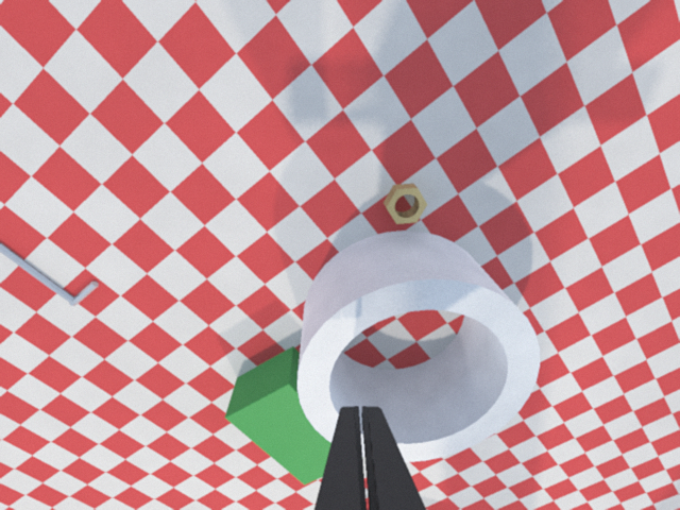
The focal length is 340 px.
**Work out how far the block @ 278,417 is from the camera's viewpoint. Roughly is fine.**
Maybe 7 inches.

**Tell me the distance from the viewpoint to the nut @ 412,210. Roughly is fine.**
I'd say 6 inches.

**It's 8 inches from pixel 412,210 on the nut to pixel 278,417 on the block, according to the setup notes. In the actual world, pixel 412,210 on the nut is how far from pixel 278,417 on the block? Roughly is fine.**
The answer is 8 inches.

